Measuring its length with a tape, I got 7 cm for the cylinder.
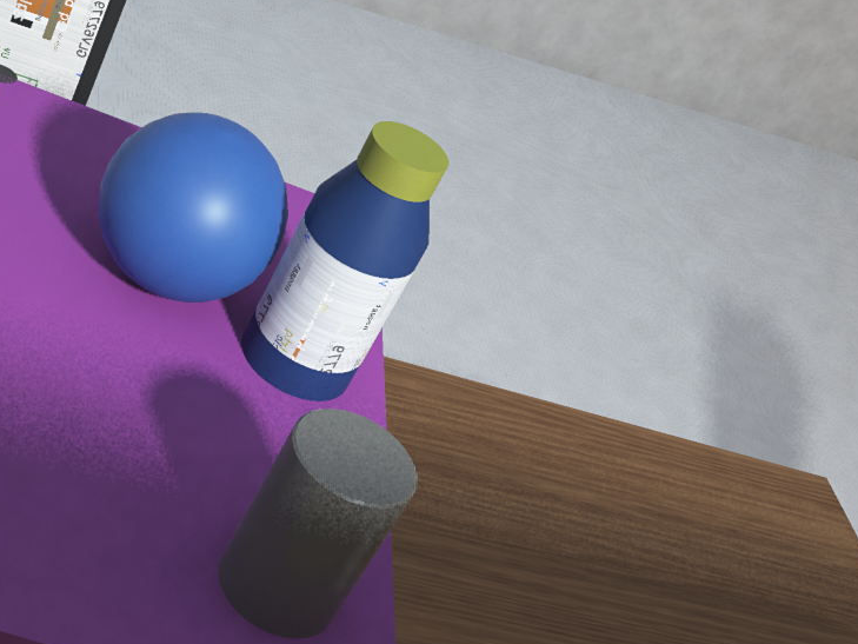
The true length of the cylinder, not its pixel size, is 7 cm.
